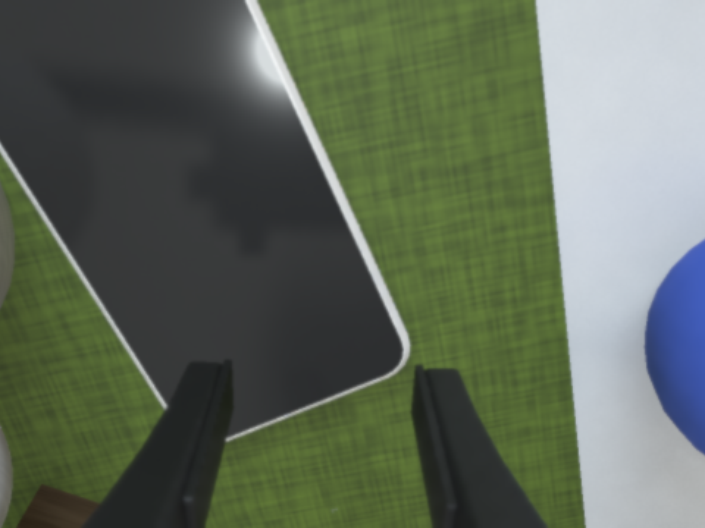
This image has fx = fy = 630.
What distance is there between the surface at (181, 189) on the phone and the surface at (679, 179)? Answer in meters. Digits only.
0.13

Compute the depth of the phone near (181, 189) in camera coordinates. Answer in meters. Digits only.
0.16

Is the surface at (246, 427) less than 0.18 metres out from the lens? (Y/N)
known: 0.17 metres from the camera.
Y

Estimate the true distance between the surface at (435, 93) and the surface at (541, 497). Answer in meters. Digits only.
0.13

